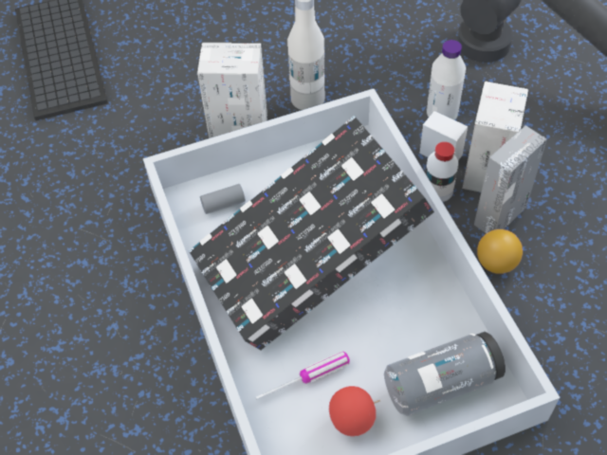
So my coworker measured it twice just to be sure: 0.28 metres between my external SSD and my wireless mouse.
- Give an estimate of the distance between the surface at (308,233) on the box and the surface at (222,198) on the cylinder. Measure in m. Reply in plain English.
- About 0.211 metres apart.
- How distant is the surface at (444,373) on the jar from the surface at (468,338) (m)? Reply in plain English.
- ~0.065 metres
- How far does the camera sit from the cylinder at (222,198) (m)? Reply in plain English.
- Roughly 1.388 metres from the viewpoint.
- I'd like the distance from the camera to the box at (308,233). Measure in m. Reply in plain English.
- Close to 1.237 metres.
